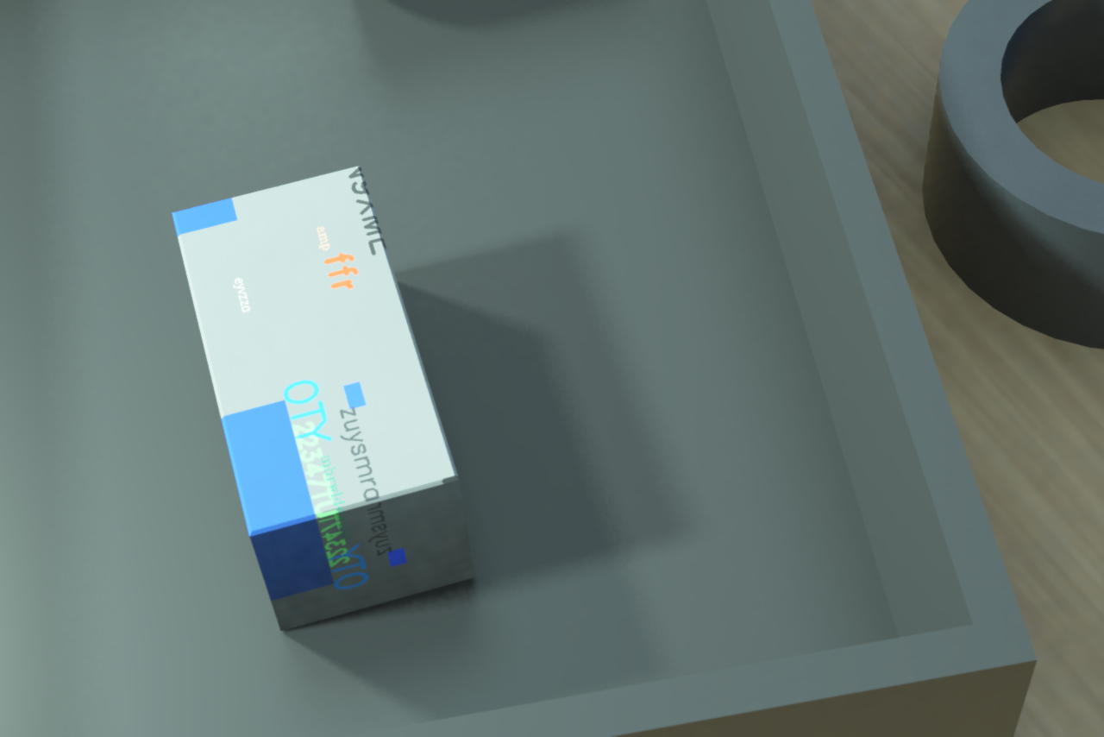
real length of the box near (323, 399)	113 mm
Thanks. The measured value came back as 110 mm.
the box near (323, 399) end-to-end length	110 mm
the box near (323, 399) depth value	497 mm
